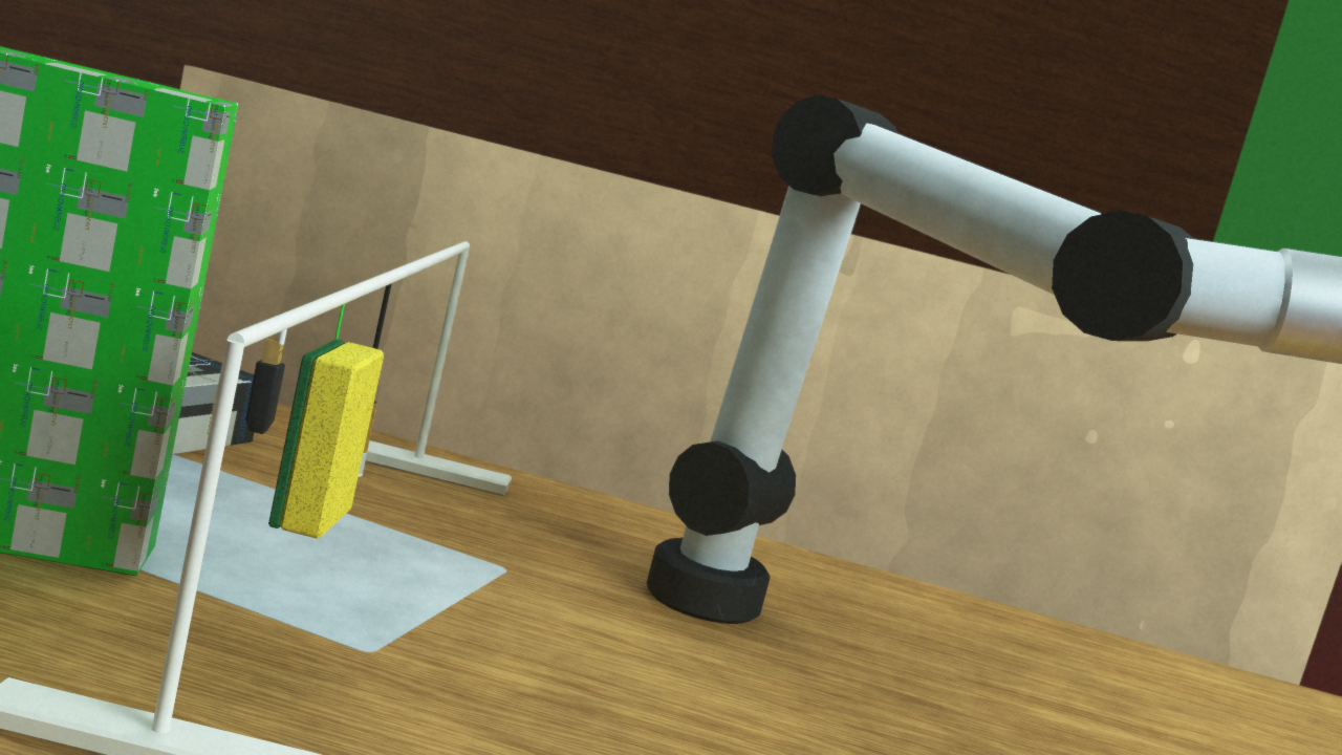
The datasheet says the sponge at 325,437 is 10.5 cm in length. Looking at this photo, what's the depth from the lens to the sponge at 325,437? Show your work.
Physical span = 10.5 cm (as stated)
Opposite edges: (305, 535), (345, 344)
Span in pixels = sqrt((345 - 305)^2 + (535 - 344)^2) = 195 px
Focal length ≈ 1390 px
Depth = focal length * physical span / span in pixels = 1390 * 10.5 / 195 = 74.8 cm
